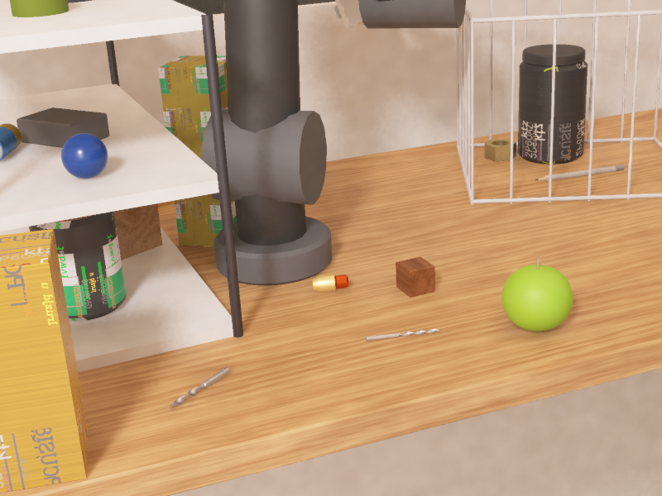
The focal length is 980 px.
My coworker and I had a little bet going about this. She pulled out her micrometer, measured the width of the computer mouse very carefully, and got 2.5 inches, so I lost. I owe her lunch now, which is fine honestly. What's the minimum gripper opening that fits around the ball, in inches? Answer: 1.5 inches.
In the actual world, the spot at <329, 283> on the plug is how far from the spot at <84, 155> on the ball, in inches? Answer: 10.6 inches.
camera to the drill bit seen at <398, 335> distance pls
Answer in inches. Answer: 34.2 inches.
